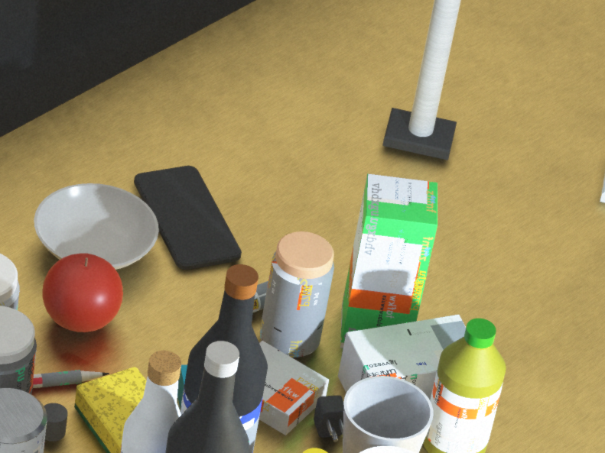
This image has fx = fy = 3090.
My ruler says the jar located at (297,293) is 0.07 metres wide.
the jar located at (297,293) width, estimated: 0.07 metres.
